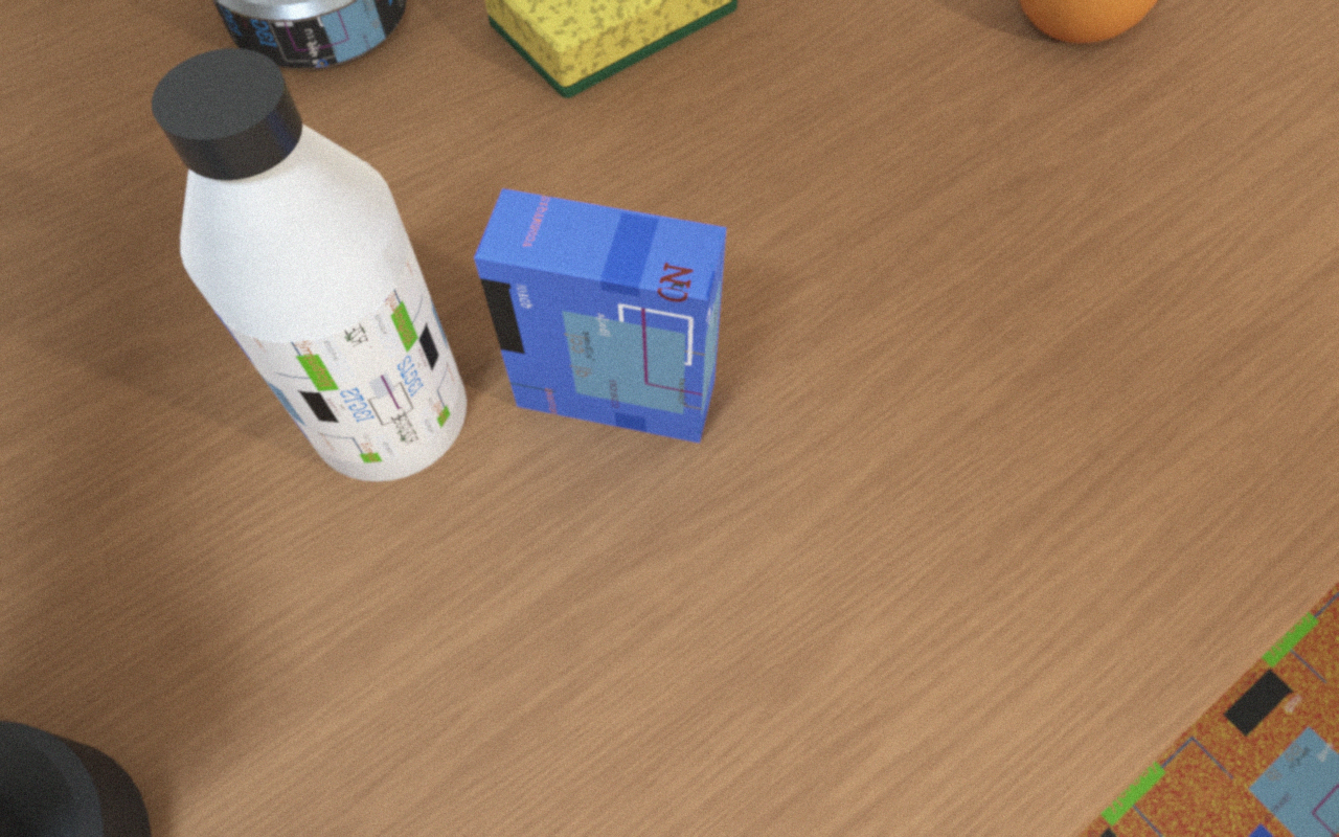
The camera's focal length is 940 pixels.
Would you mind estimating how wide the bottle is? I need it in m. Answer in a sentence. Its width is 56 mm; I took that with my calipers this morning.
Edge to edge, the bottle spans 0.056 meters.
